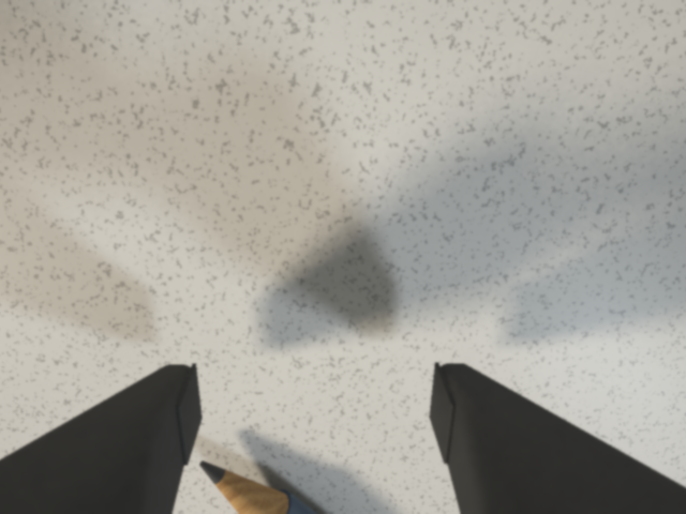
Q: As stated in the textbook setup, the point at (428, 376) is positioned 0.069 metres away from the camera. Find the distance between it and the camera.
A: 0.069 metres.
